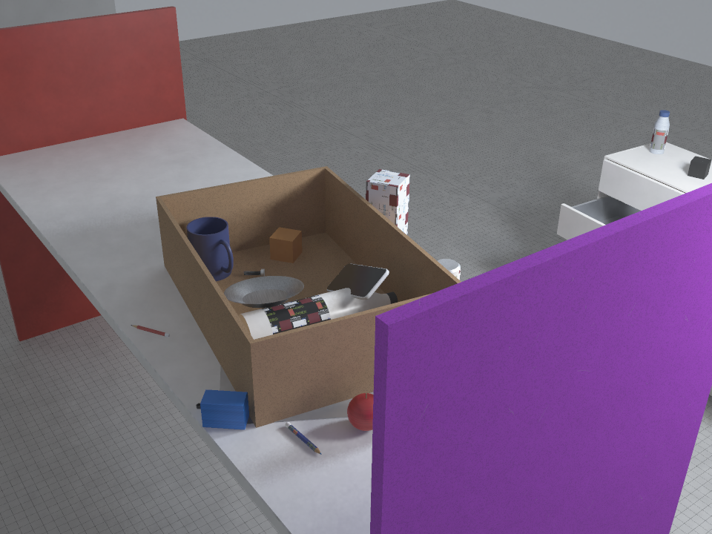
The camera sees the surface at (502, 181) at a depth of 3804 millimetres.
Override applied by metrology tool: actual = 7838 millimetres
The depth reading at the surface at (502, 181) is 7838 millimetres.
